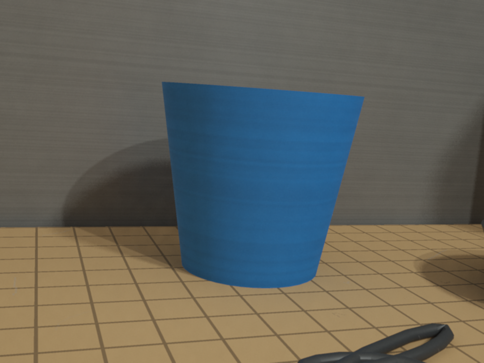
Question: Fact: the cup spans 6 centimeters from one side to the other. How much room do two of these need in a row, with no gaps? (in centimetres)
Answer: Going by the figure you gave, it's 12 centimeters.

